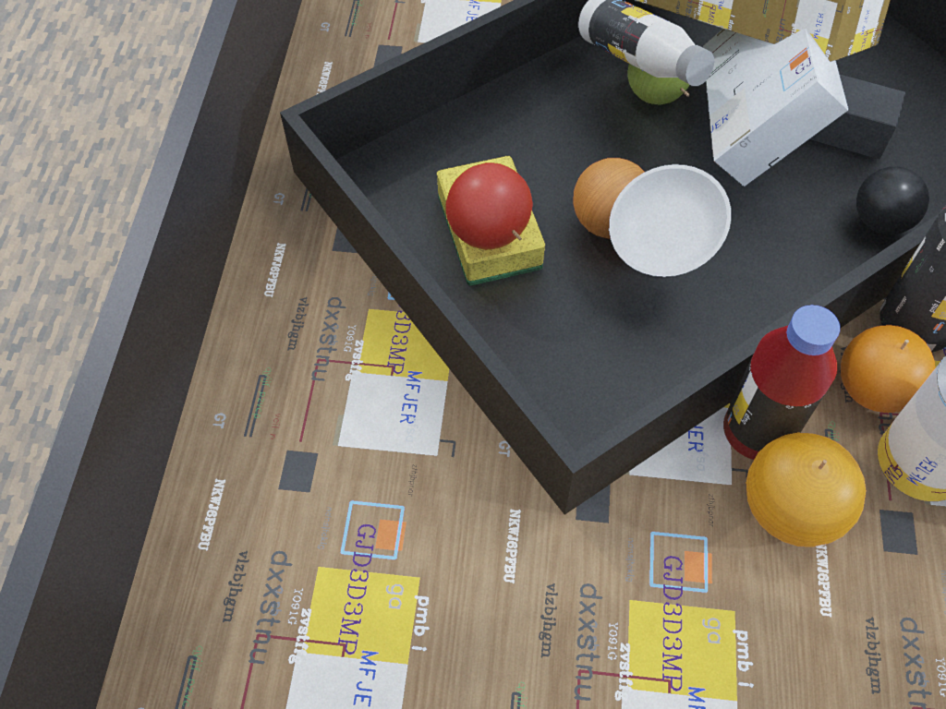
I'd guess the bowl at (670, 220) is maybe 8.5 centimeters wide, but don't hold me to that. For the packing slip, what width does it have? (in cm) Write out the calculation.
Depth ≈ 78.1 cm
Endpoints: (610, 220), (730, 220)
Apparent span = 730 − 610 = 120 px
Focal length ≈ 1000 px
True span = depth × apparent span ÷ focal length = 78.1 × 120 ÷ 1000 = 9.4 cm
